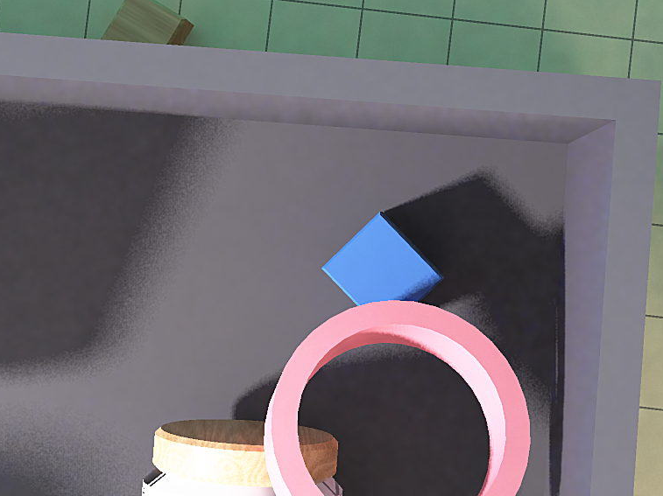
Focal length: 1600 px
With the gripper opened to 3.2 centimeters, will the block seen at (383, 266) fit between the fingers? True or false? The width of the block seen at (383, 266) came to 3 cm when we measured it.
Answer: true
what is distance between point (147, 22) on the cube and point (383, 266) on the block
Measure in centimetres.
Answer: 12.7 centimeters
